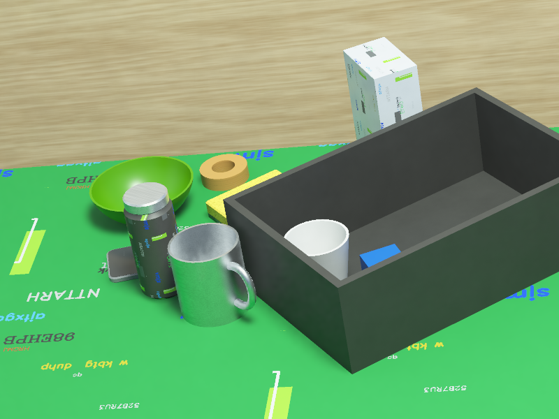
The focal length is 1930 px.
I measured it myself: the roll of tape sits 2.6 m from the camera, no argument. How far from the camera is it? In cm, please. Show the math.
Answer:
Depth ~ 260.0 cm (from the question)
Answer: 260.0 cm
